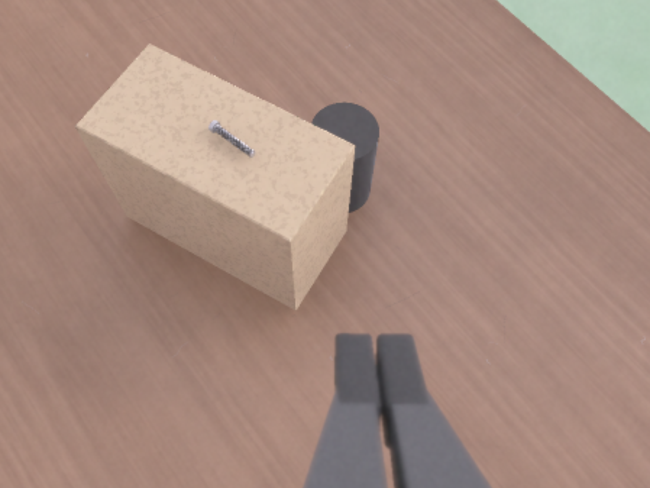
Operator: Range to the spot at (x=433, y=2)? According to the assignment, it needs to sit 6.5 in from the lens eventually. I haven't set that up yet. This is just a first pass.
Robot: 19.4 in
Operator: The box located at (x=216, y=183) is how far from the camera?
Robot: 12.1 in
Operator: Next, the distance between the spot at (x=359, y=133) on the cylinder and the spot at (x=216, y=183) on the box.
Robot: 3.8 in
